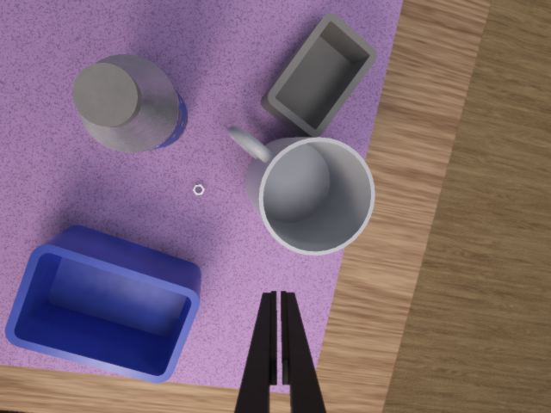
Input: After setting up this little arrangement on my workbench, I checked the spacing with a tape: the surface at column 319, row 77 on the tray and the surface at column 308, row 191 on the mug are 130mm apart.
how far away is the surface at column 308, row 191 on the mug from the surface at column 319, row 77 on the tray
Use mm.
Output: 130
